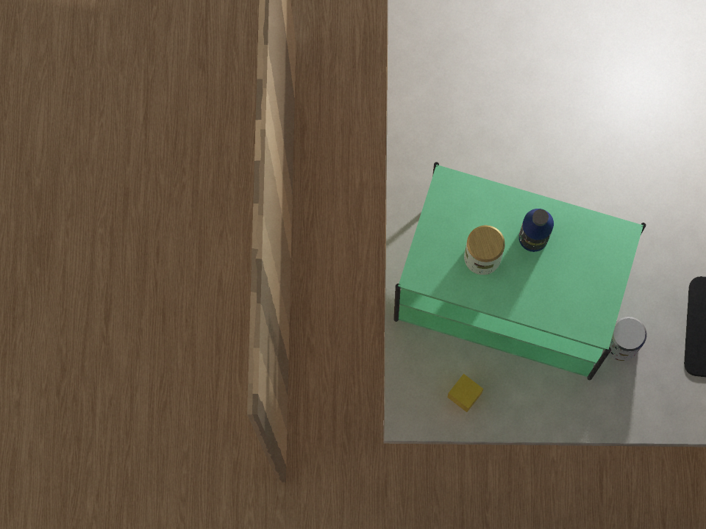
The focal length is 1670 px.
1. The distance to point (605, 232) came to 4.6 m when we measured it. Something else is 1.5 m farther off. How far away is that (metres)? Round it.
6.1 m
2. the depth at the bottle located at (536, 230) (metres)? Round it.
approximately 4.4 m
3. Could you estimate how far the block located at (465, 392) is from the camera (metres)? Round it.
approximately 4.8 m
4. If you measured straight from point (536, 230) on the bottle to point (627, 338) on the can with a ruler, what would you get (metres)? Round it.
approximately 0.6 m
